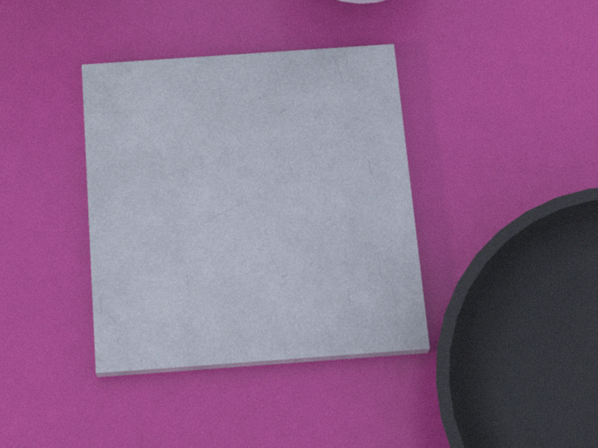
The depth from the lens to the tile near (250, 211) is 0.4 m.
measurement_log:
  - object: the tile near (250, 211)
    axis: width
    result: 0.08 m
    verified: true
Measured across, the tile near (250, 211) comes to 0.08 m.
